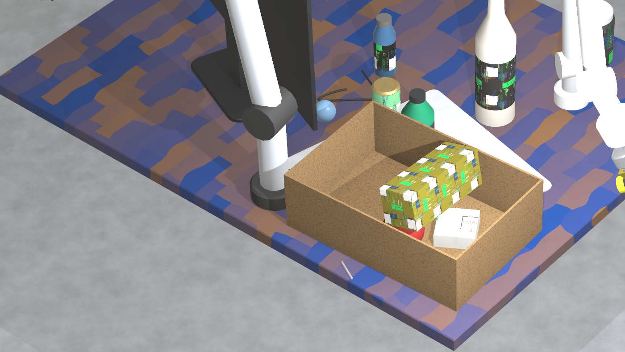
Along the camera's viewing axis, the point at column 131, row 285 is 5.48m out.
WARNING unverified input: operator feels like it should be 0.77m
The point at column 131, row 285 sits 5.48m from the camera.
